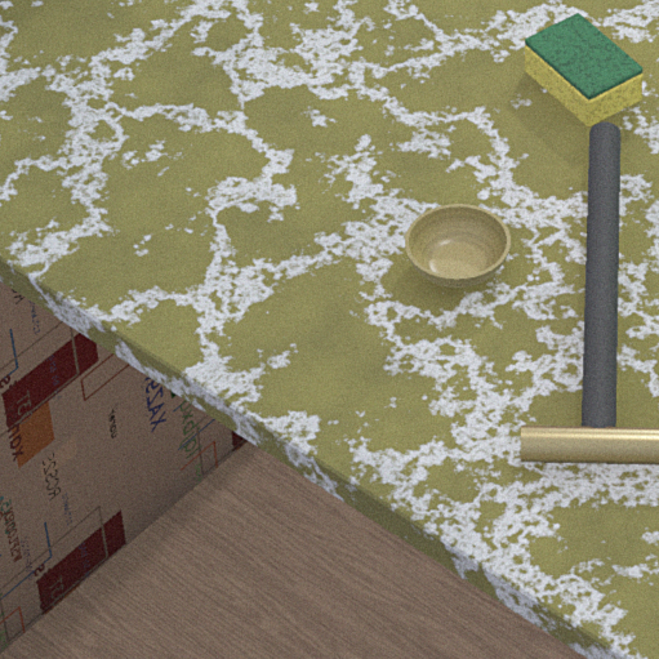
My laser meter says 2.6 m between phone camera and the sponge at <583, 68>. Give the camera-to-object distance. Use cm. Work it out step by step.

Depth = 260.0 cm, as given
Answer: 260.0 cm
